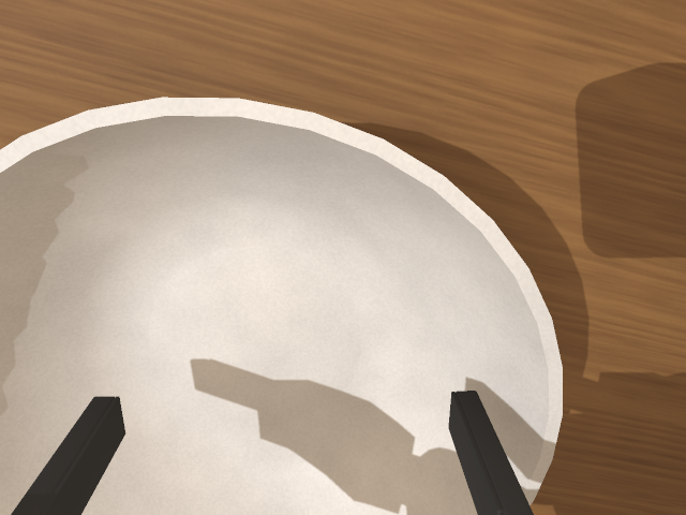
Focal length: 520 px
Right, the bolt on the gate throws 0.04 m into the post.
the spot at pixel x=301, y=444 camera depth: 0.16 m
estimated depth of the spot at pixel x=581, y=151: 0.13 m
